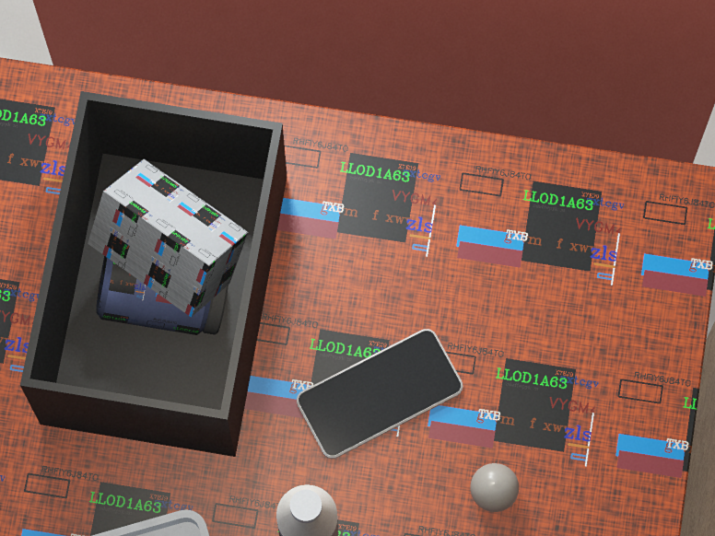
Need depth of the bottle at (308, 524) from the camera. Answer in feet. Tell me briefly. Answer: I'd say 8.6 ft.
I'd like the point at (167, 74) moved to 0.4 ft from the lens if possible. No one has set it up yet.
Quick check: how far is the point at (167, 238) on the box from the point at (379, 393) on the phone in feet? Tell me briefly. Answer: About 0.9 ft apart.
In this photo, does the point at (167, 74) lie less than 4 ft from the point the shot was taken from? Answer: No.
